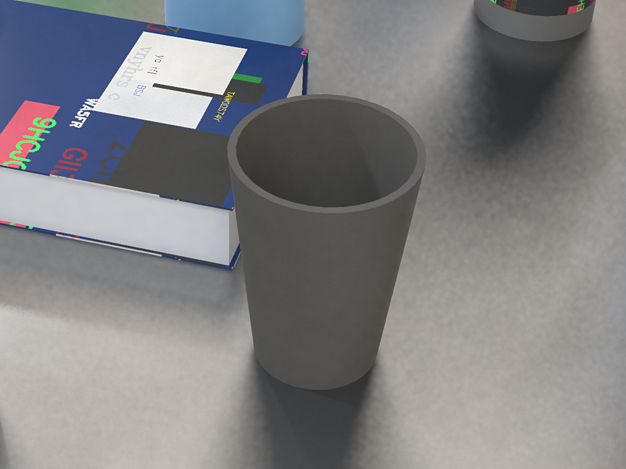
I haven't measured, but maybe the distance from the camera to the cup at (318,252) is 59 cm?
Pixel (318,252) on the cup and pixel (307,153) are 6 cm apart.
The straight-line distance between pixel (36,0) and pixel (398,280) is 28 cm.
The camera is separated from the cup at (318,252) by 47 cm.
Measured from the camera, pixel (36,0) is 73 cm away.
